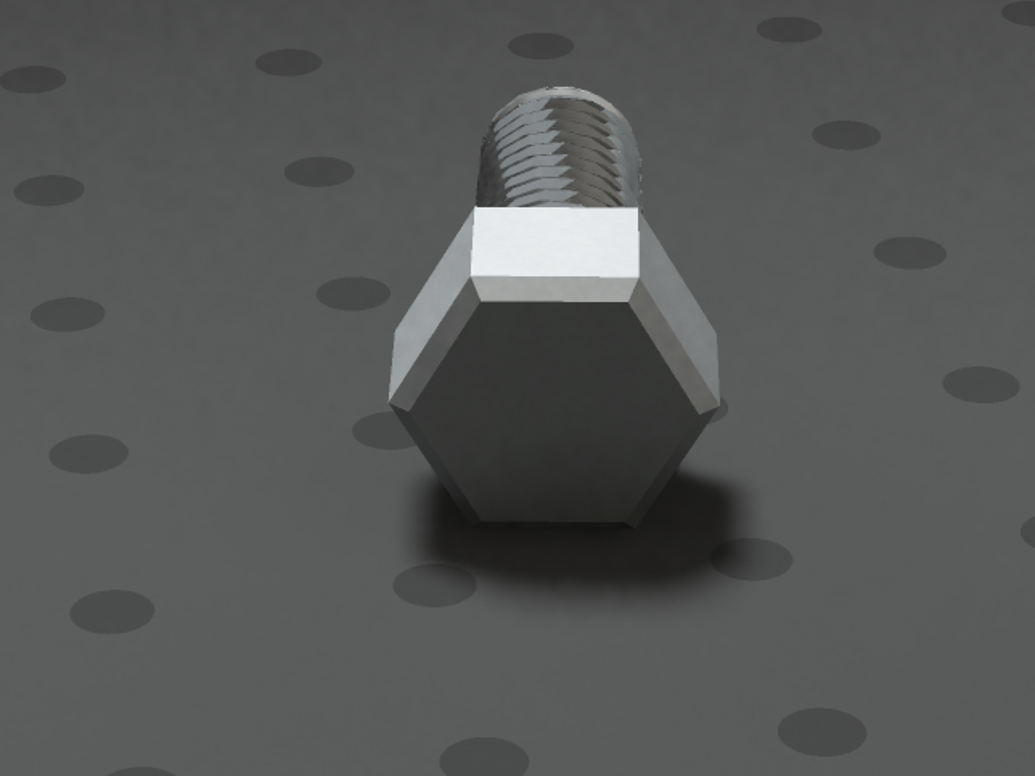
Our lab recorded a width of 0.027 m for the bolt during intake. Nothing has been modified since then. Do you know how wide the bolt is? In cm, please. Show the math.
True span ≈ 2.7 cm (given)
Answer: 2.7 cm
